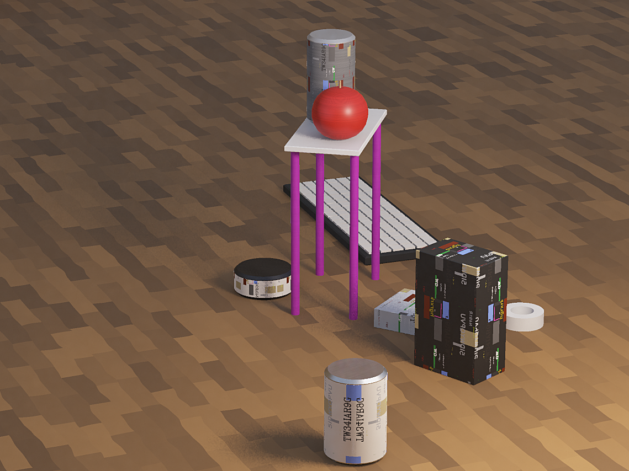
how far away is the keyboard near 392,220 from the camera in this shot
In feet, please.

Around 11.5 ft

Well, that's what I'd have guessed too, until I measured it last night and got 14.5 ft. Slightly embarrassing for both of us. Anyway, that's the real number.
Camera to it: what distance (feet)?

14.5 ft

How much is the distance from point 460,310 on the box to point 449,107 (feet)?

Around 5.1 ft

